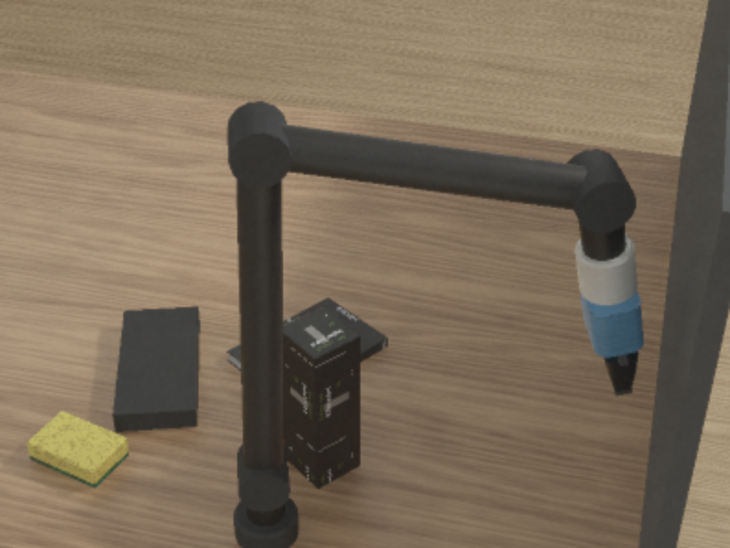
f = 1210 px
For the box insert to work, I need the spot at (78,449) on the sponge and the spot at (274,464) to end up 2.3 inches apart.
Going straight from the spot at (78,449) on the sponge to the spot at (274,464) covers 11.5 inches.
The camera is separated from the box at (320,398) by 53.3 inches.
